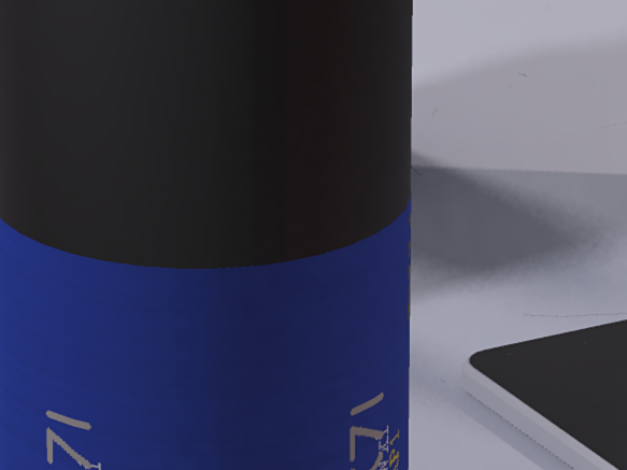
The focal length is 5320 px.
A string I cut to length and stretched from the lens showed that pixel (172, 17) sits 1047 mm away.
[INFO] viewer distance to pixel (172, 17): 1047 mm
